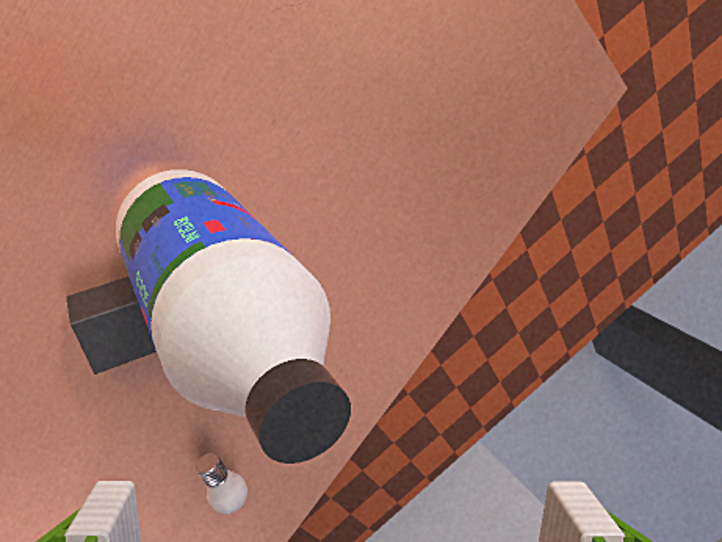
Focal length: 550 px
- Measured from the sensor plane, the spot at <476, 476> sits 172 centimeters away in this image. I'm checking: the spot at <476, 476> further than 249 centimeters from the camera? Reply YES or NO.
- NO
